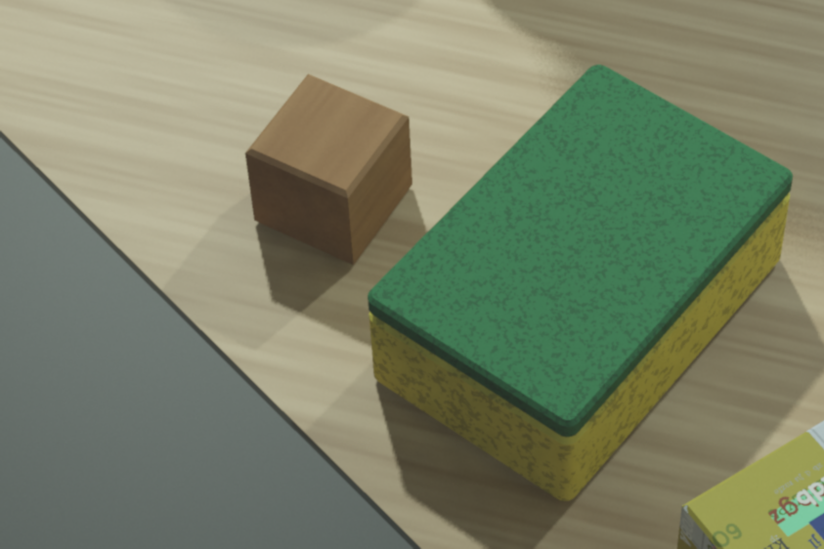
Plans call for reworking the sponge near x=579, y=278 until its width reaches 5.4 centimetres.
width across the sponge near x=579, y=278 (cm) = 6.3
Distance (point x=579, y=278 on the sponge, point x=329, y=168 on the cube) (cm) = 6.7
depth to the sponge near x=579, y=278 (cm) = 51.4
